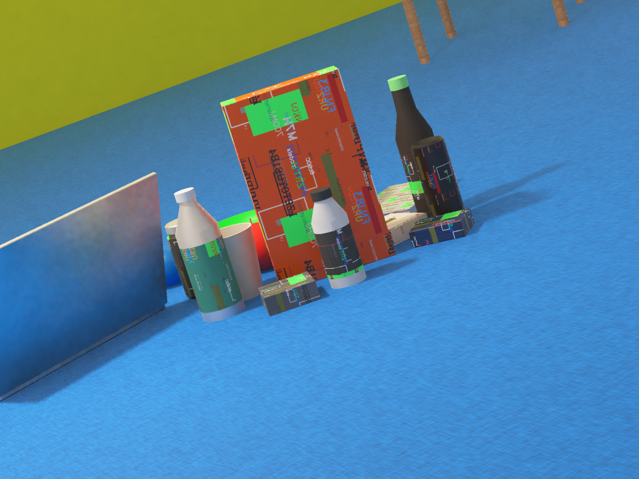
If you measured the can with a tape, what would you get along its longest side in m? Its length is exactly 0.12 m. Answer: 0.12 m
